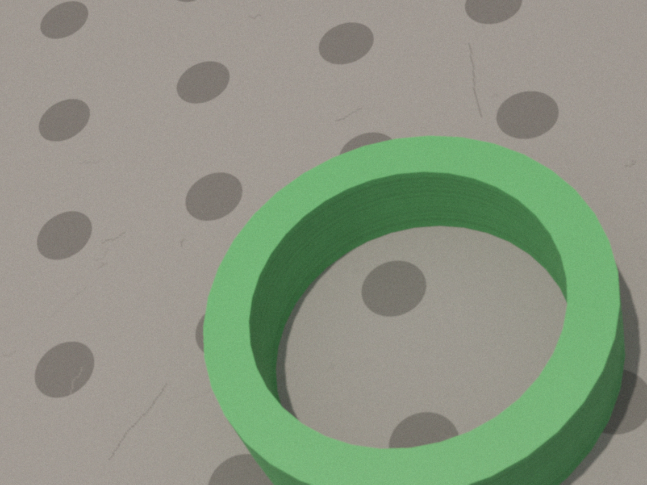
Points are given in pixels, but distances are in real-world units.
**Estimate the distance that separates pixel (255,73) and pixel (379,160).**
78 mm

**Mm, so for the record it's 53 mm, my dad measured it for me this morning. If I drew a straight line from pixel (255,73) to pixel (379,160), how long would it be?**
53 mm

